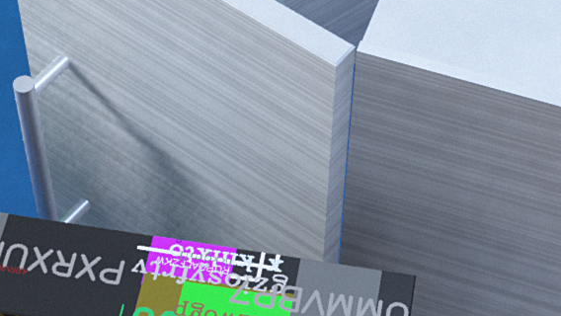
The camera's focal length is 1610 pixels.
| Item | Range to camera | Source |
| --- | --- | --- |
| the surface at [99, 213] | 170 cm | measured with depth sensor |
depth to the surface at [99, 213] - 170 cm
